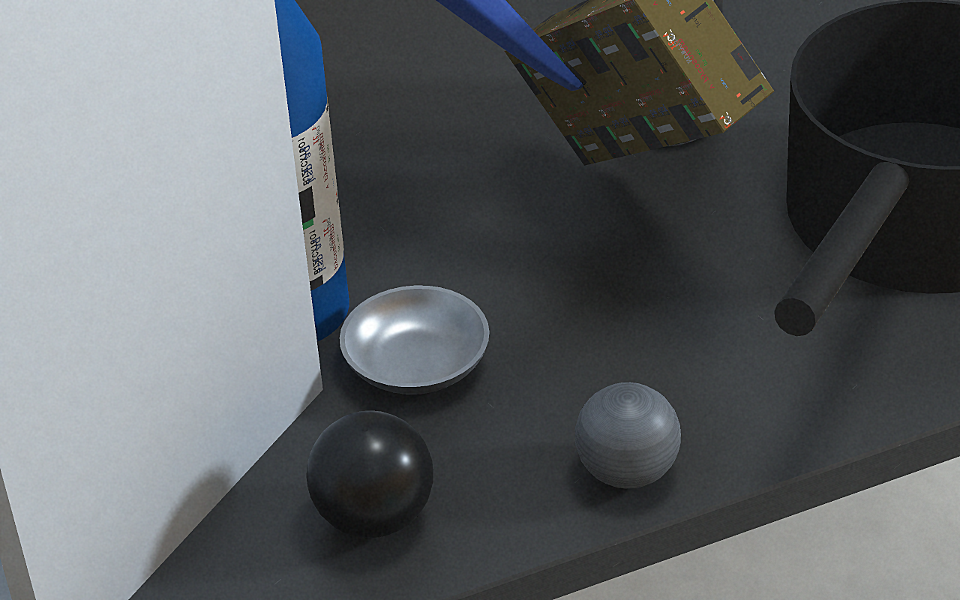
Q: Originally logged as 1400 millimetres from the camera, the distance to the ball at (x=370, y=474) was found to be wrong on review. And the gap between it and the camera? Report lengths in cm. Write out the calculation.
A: Real span ≈ 6.5 cm
Opposite edges: (307, 474), (433, 474)
Span in pixels = 433 - 307 = 126 px
Focal length ≈ 2160 px
Distance from the camera = focal length × real span / span in pixels = 2160 × 6.5 / 126 = 111.4 cm
